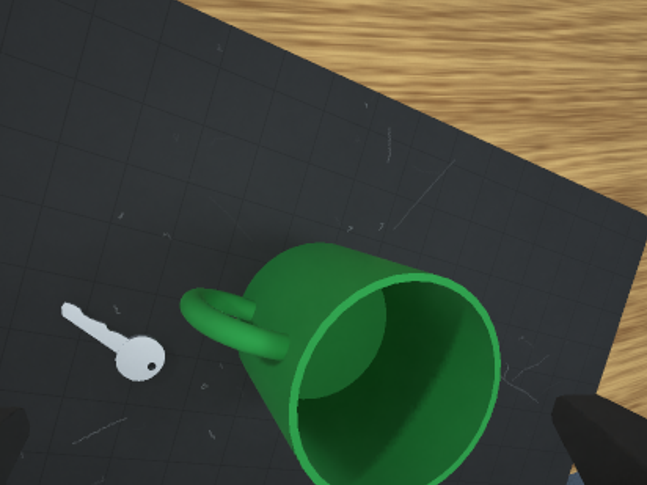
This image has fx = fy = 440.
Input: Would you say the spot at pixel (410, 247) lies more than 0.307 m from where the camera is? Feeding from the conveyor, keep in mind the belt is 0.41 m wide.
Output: no
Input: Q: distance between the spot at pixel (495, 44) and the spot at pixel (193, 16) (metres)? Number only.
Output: 0.175
